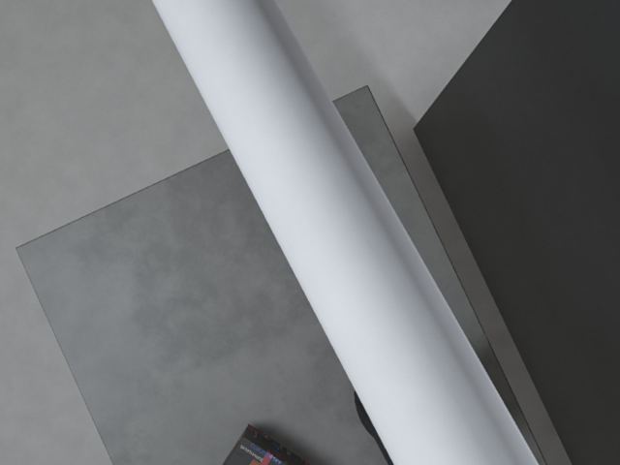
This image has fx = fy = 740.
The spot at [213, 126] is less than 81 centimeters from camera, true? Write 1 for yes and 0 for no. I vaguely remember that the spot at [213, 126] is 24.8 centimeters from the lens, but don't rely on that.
0
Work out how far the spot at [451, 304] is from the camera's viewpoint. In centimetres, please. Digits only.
98.8
